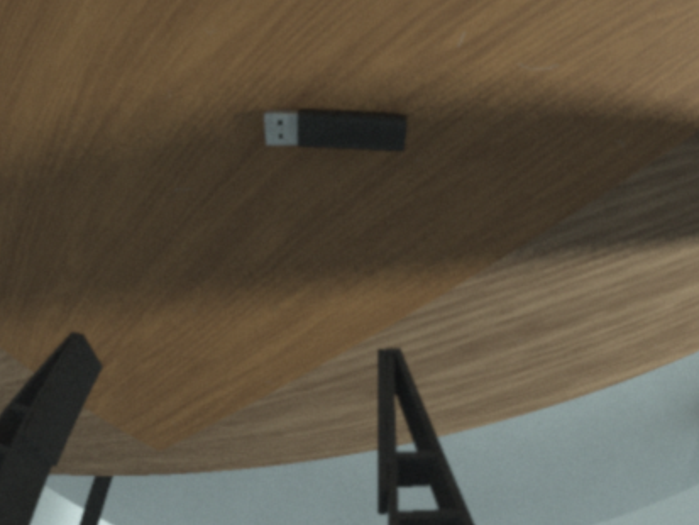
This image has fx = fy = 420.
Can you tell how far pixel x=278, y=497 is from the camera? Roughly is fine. approx. 238cm
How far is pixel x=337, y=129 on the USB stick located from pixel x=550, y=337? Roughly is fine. approx. 17cm
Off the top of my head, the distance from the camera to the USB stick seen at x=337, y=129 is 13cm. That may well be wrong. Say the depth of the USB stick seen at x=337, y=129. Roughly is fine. approx. 14cm
